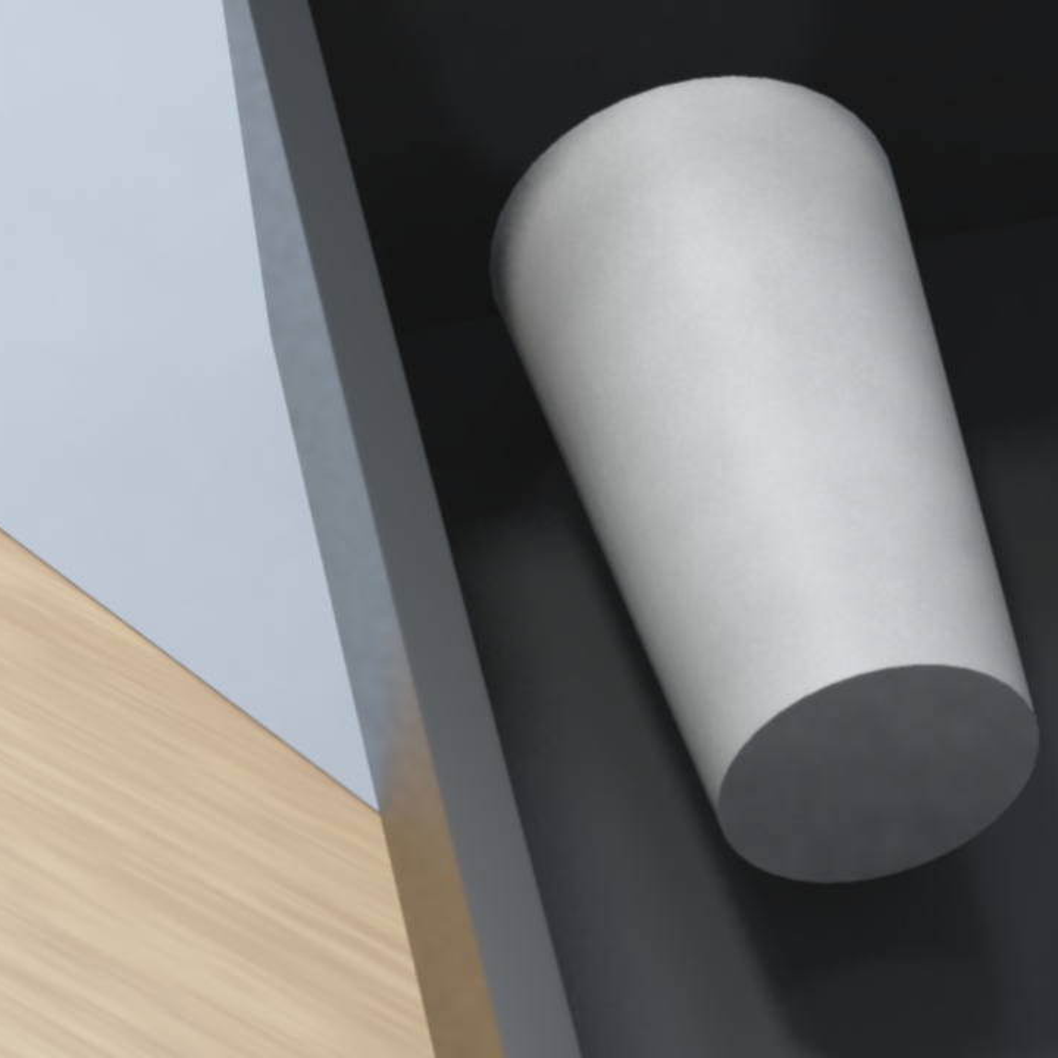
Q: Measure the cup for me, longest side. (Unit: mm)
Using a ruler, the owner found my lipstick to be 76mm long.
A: approx. 124mm
